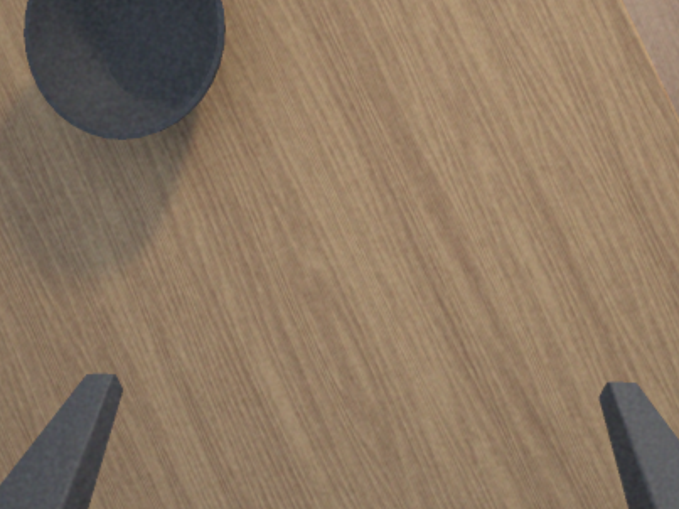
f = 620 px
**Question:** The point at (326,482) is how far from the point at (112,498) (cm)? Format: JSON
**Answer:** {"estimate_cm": 14.1}

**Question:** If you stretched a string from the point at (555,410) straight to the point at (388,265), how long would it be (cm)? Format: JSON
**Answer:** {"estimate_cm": 12.2}

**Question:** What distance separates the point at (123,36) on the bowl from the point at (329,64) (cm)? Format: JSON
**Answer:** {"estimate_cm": 12.5}

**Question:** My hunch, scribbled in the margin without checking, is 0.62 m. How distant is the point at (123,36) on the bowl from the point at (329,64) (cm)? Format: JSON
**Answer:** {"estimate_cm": 12.5}

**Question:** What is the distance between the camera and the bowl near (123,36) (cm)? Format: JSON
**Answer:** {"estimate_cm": 37.4}

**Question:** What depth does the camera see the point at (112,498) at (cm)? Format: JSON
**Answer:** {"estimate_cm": 39.5}

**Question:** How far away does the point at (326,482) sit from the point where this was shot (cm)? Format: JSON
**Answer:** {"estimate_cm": 36.6}

